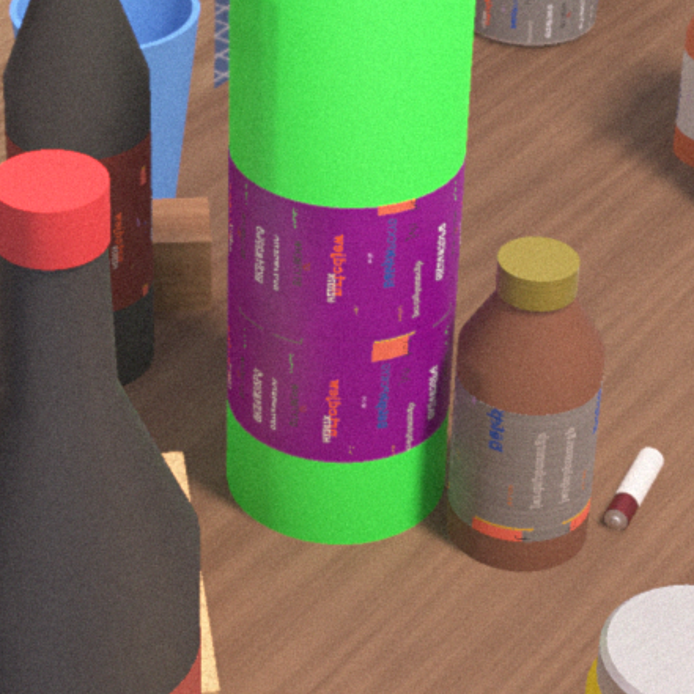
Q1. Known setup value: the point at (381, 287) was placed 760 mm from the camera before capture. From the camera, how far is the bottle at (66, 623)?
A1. 547 mm

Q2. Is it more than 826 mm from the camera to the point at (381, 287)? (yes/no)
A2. no

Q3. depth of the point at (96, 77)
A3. 810 mm

